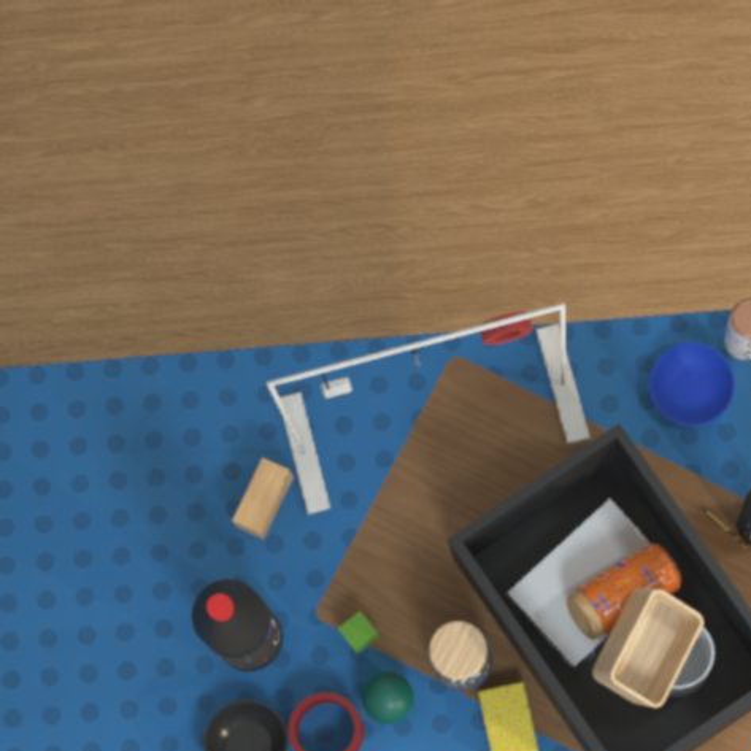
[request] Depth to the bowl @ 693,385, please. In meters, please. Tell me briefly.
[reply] Approximately 3.6 meters.
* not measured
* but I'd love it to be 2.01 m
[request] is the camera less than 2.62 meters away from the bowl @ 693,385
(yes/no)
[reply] no
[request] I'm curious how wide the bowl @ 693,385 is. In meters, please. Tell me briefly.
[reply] About 0.11 meters across.
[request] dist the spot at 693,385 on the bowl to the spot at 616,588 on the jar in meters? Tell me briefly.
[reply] approx 0.34 meters
